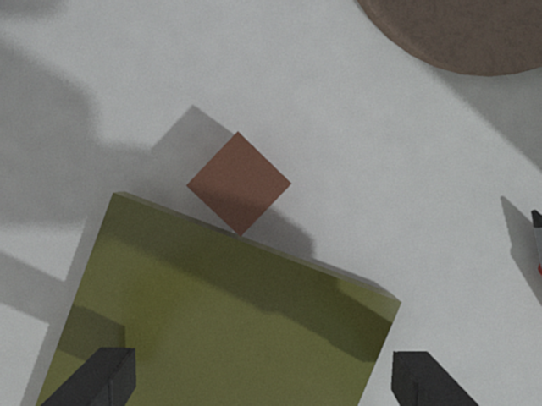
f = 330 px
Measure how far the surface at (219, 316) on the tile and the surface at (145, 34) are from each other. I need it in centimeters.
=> 9.1 cm
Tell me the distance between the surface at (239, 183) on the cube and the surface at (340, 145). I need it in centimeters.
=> 3.9 cm
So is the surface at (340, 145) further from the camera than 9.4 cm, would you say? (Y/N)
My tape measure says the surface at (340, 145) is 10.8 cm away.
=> Y
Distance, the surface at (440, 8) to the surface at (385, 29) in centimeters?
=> 1.7 cm
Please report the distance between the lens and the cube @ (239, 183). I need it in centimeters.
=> 8.8 cm
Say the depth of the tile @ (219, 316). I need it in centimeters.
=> 10.2 cm
